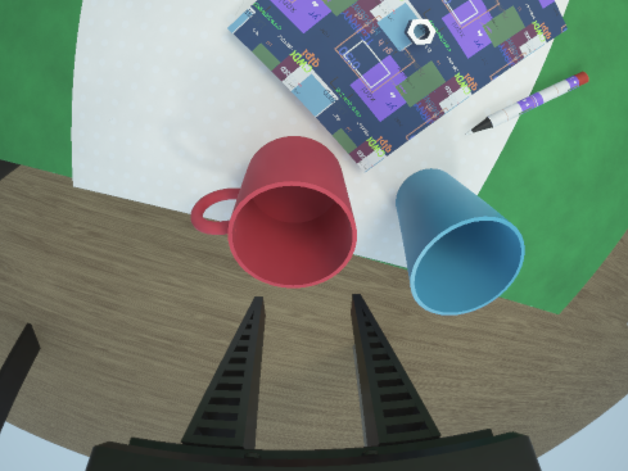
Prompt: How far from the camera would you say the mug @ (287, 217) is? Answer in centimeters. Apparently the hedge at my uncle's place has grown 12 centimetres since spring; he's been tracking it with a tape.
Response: Approximately 31.8 centimetres.

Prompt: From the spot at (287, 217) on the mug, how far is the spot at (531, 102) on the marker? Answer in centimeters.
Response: Approximately 25.2 centimetres.

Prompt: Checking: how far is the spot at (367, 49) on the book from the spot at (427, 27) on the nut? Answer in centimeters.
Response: Approximately 4.9 centimetres.

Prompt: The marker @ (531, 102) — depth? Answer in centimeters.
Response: Approximately 24.7 centimetres.

